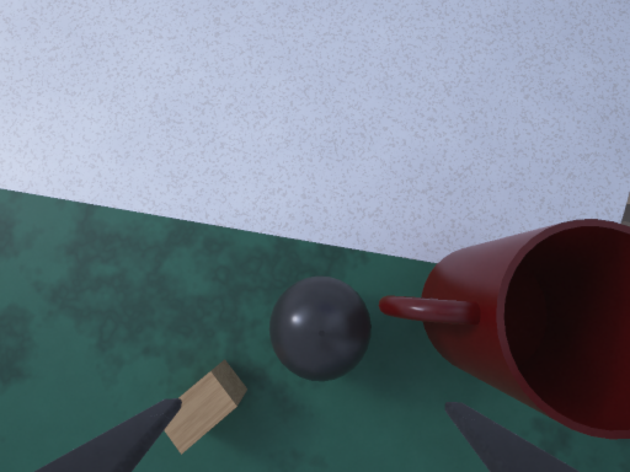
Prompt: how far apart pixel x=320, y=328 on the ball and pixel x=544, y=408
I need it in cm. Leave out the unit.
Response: 9.2

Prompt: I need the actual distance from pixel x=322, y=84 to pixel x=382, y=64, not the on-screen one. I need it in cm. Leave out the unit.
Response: 4.6

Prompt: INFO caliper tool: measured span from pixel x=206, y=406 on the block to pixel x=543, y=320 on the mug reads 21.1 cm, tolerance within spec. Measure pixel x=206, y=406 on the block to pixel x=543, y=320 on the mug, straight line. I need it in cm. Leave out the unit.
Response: 21.1

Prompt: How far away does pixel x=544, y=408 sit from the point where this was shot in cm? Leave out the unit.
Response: 12.6

